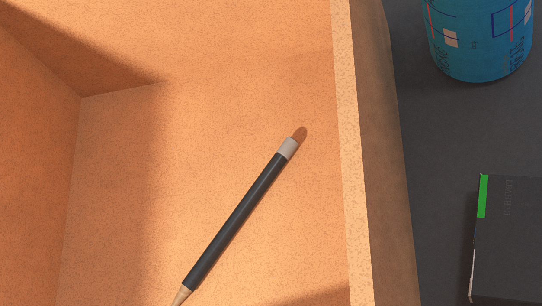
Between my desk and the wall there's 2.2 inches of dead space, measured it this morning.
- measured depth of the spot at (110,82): 20.8 inches.
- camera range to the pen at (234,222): 17.5 inches.
